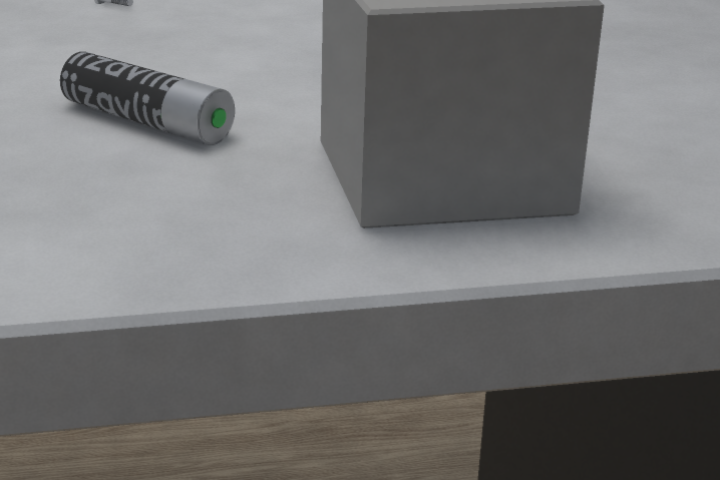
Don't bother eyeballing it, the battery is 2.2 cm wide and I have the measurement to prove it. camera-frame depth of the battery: approximately 41.5 cm
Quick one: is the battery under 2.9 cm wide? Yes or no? yes
